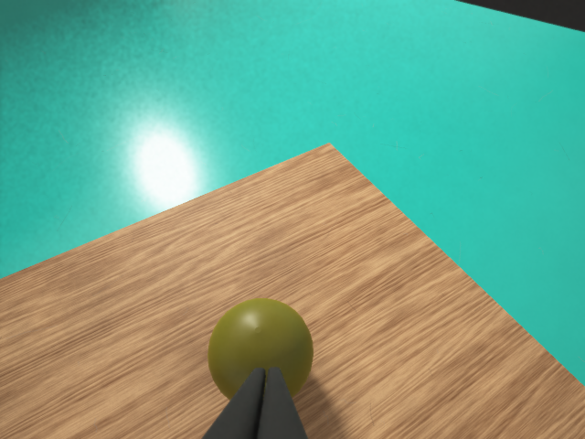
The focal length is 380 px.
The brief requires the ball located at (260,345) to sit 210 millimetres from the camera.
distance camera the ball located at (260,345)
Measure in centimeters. 18.1
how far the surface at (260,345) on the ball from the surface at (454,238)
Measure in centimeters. 18.5
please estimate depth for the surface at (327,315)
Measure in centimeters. 25
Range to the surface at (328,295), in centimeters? 25.9
